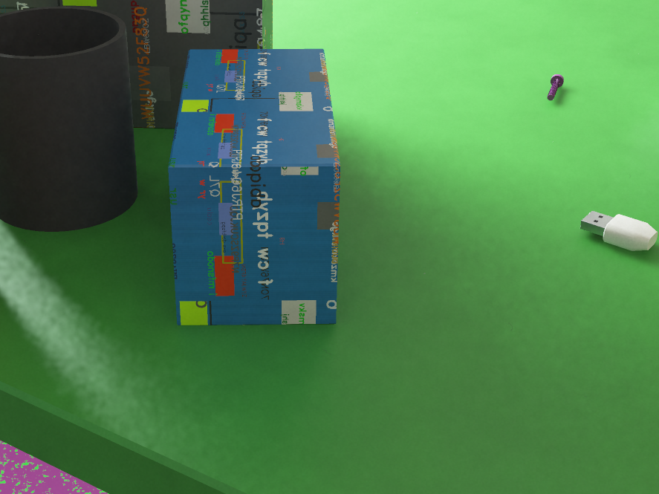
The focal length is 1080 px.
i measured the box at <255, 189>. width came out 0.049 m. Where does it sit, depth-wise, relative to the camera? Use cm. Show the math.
Actual span ≈ 4.9 cm (your figure)
Endpoints: (169, 187), (339, 187)
Span in the image = 339 - 169 = 170 px
Distance from the camera = focal length * actual span / span in the image = 1080 * 4.9 / 170 = 31.1 cm
